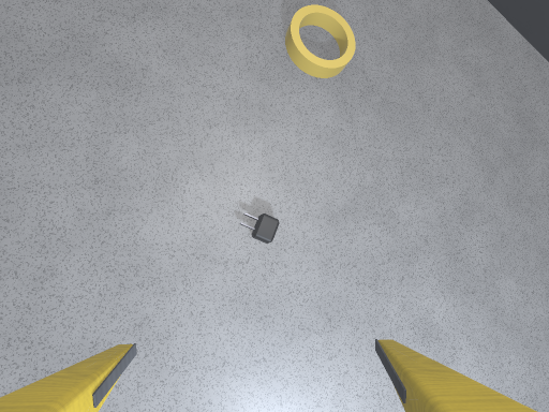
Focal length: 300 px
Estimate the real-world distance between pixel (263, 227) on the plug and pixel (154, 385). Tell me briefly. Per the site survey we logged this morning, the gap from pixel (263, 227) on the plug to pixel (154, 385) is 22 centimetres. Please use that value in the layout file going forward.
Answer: Pixel (263, 227) on the plug and pixel (154, 385) are 22 centimetres apart.
